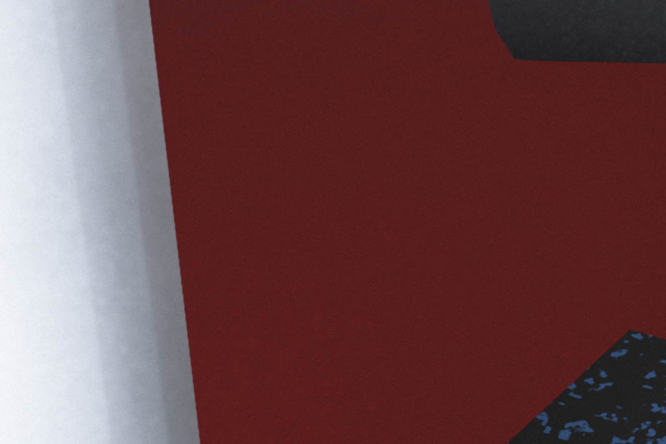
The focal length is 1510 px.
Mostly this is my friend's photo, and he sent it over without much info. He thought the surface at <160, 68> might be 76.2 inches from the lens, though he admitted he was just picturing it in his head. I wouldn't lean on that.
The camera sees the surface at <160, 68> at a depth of 132.5 inches.
